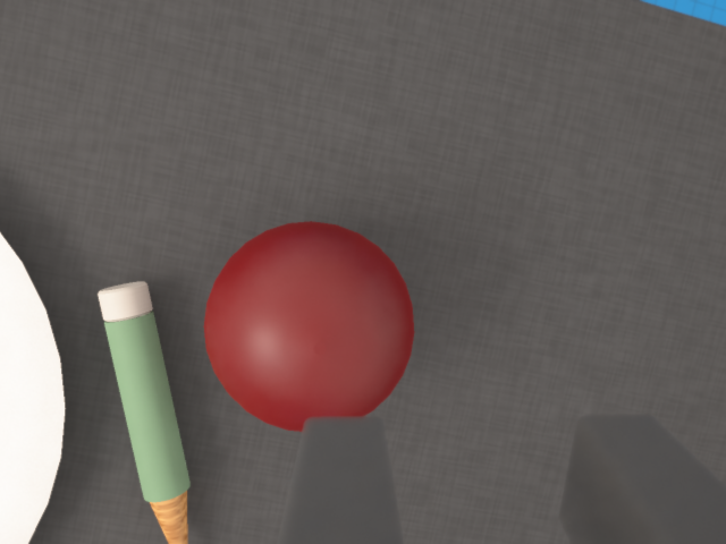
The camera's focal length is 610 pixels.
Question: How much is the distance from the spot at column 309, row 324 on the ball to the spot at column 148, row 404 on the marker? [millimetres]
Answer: 89

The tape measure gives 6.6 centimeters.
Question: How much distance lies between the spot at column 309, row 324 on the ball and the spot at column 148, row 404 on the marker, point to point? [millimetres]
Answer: 66

